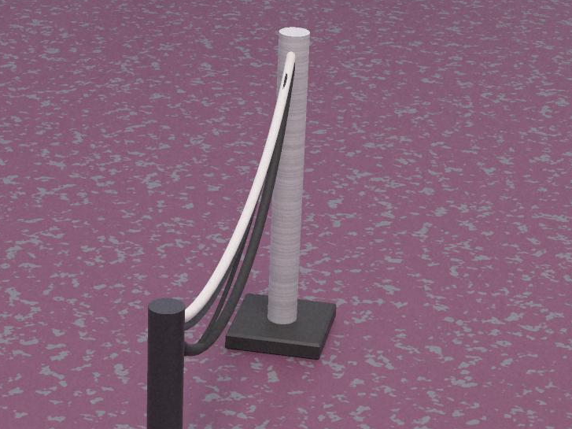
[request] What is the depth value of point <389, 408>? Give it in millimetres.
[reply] 1454 mm
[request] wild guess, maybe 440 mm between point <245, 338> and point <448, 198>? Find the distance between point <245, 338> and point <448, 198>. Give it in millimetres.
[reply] 402 mm
